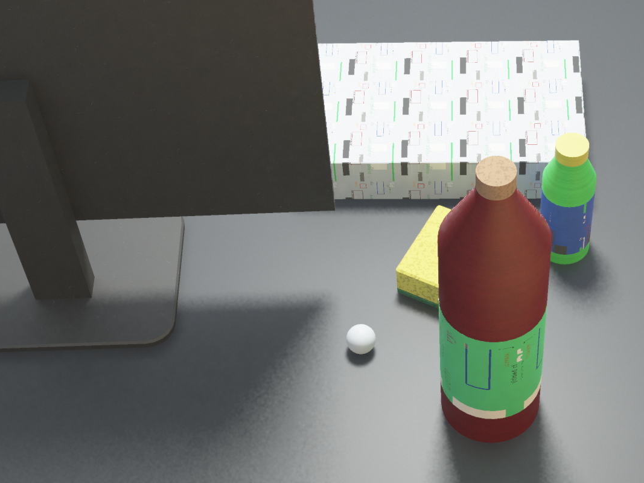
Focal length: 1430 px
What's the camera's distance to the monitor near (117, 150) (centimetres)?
roughly 125.9 centimetres
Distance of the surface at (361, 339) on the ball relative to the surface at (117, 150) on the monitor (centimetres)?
roughly 27.8 centimetres
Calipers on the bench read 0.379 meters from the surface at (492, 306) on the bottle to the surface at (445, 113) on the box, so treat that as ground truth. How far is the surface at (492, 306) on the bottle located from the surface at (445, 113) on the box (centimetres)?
37.9 centimetres
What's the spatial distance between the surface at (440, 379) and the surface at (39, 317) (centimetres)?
roughly 39.6 centimetres
